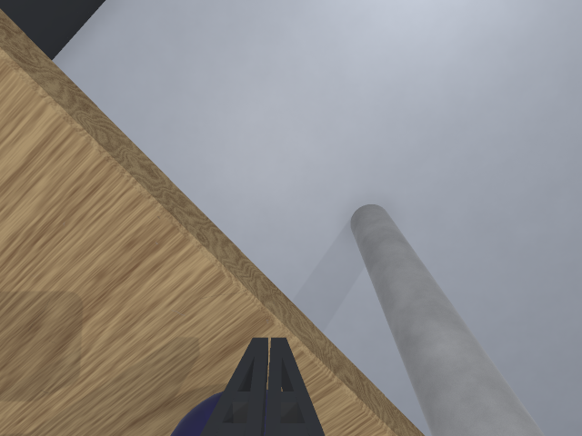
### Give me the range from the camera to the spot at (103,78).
83.6 cm.

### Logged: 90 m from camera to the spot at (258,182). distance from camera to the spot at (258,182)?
I think there's been a mix-up: it looks like 90.5 cm, not 90 m.

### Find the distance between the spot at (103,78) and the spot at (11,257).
78.5 cm.

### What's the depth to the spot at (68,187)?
15.4 cm.

